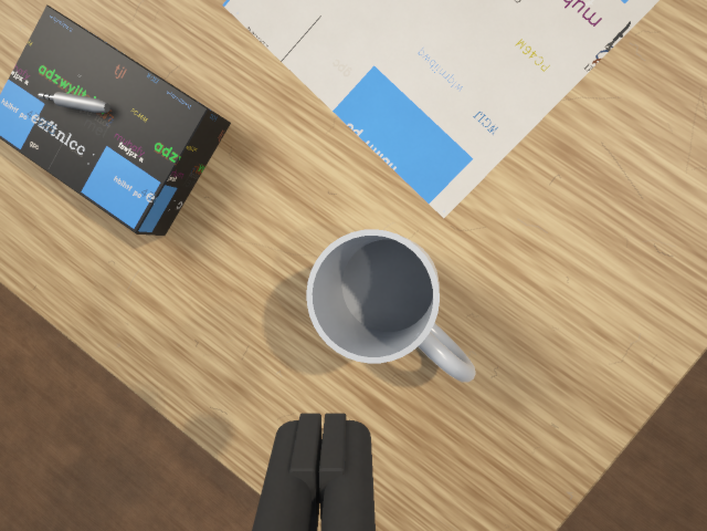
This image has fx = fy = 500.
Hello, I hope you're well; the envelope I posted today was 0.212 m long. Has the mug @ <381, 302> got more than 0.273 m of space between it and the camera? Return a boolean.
True

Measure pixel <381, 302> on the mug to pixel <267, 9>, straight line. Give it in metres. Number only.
0.211

